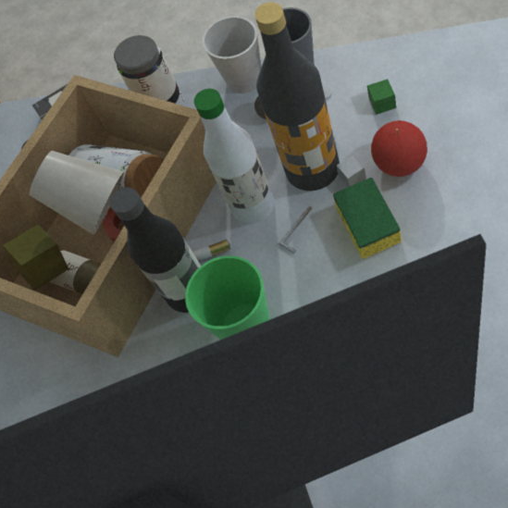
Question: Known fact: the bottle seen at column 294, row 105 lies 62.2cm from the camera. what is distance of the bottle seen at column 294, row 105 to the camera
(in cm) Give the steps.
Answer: Depth ≈ 62.2 cm, as given
So the depth is 62.2 cm.
